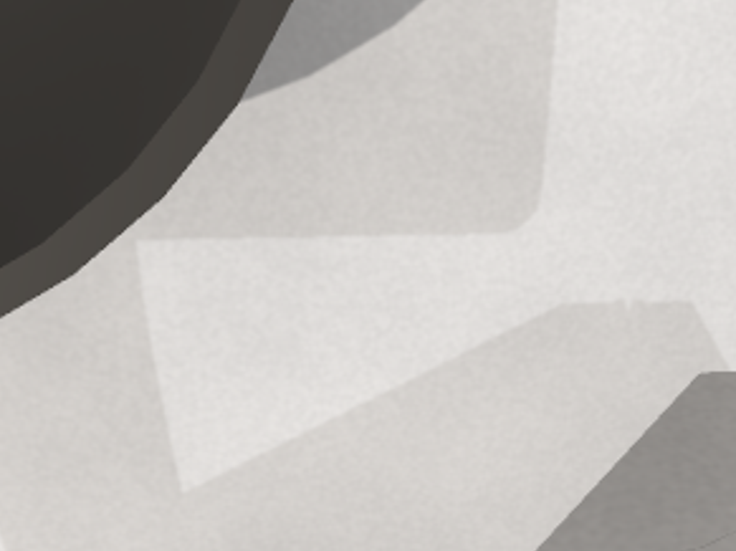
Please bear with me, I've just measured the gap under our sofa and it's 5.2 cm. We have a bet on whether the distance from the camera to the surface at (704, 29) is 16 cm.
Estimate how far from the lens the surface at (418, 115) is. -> About 12.7 cm.
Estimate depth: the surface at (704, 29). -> About 12.3 cm.
